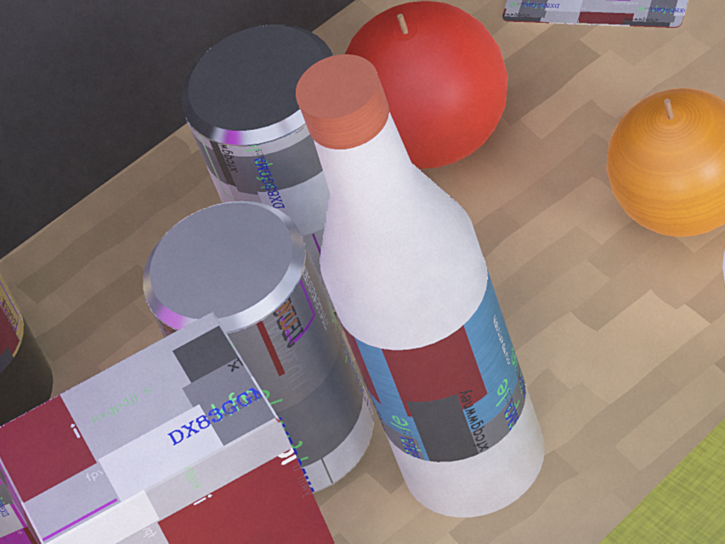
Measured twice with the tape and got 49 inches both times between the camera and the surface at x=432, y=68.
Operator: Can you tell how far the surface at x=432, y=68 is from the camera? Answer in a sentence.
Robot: That's given as 49 inches.
